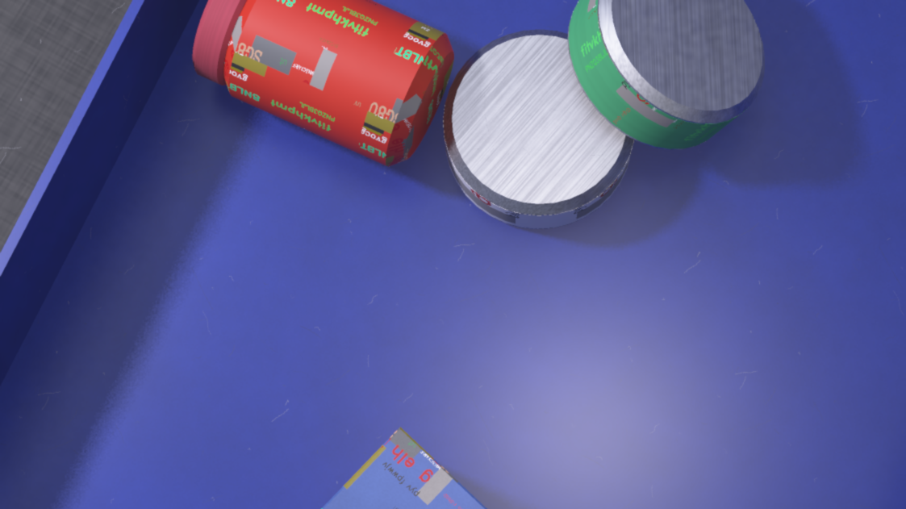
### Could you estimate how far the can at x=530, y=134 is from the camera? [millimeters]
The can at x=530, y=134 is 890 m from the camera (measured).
About 888 millimetres, going by the photo. Is 890 m a typo?

